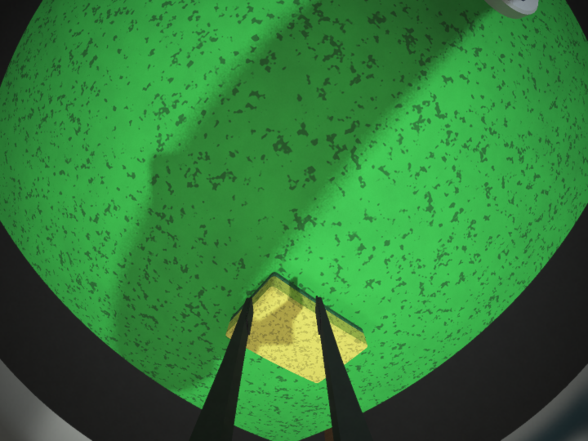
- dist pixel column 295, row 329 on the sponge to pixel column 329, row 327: 73 millimetres.
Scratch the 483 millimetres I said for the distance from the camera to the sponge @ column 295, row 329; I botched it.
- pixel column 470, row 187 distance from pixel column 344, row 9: 172 millimetres.
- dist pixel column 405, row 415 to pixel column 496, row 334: 813 millimetres.
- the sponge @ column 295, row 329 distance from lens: 195 millimetres.
